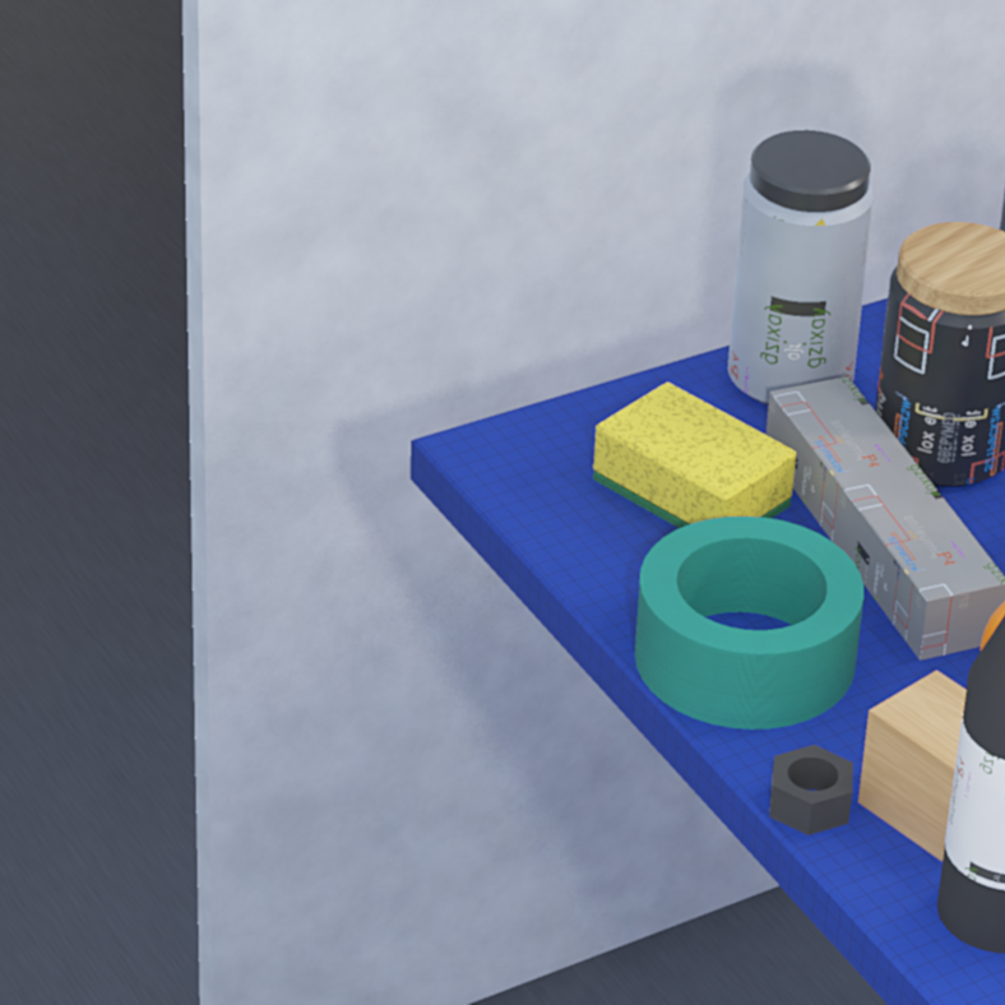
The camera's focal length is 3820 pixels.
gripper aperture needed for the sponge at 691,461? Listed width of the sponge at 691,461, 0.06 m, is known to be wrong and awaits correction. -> 0.07 m
